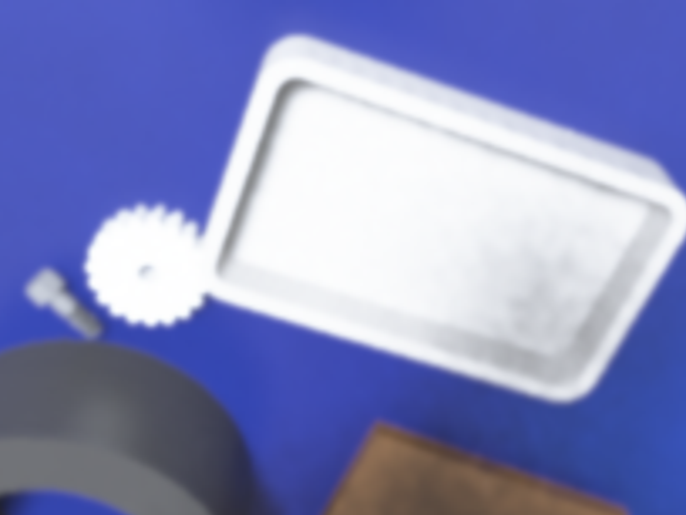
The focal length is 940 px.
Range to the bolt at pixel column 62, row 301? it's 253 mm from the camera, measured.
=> 253 mm.
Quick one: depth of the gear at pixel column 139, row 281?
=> 247 mm.
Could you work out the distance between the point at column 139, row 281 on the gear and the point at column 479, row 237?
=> 90 mm.
